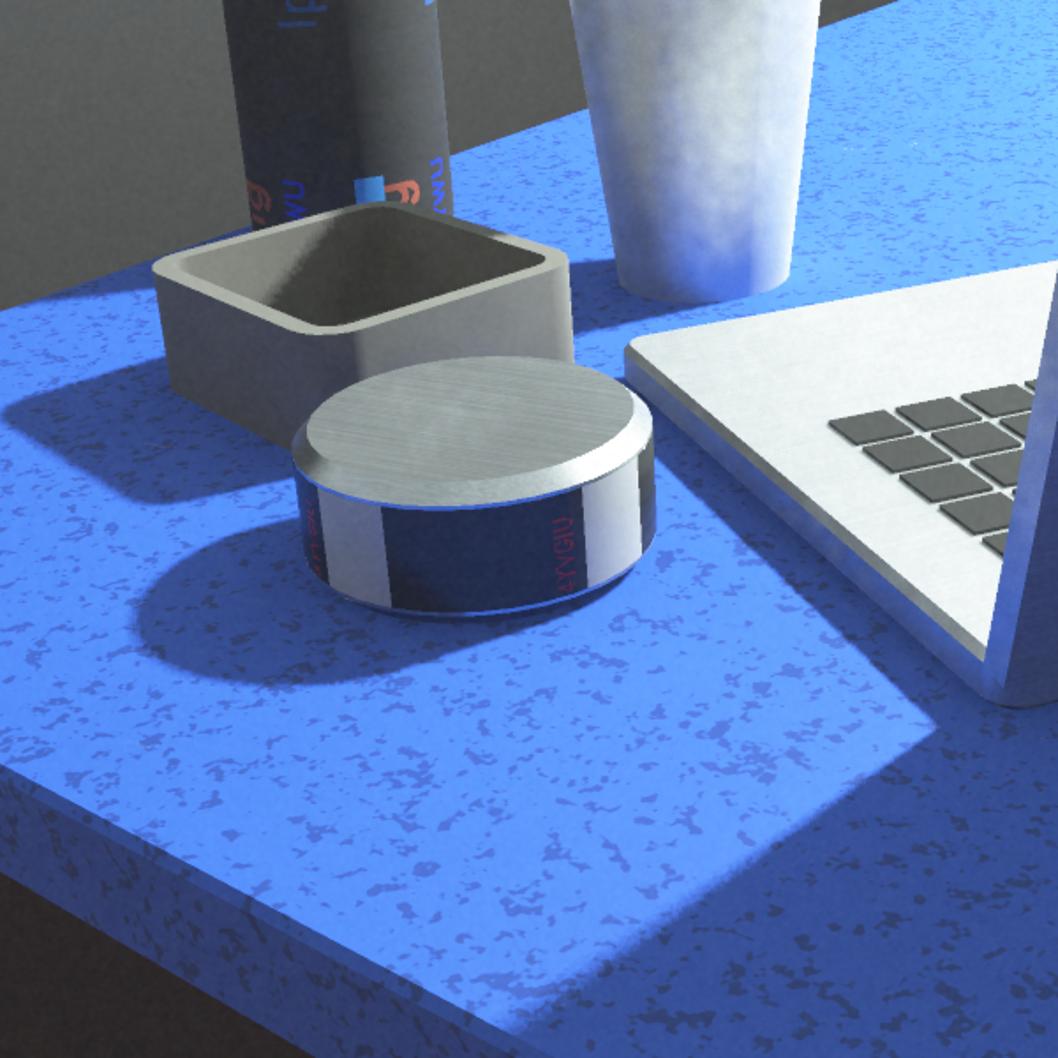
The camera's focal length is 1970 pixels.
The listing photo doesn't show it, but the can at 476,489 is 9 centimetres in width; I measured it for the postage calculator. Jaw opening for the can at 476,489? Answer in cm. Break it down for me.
True size = 9.0 cm, as given
So the width is 9.0 cm.
